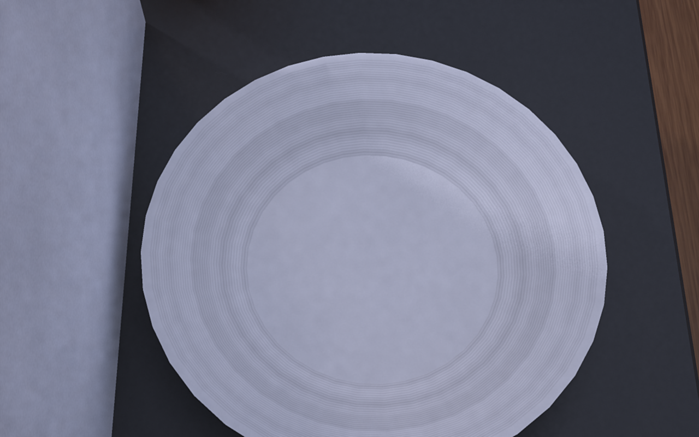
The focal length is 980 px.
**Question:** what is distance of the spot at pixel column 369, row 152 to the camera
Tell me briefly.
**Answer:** Looks like 38.4 centimeters.

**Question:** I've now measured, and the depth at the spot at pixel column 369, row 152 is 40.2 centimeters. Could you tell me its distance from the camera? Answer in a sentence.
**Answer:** I'll go with the given 40.2 centimeters.

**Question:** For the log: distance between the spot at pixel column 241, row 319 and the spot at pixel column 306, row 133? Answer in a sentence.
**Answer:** It comes to 8.4 centimeters.

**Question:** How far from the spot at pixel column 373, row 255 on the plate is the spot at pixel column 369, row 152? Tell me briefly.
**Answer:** Straight line: 4.6 centimeters.

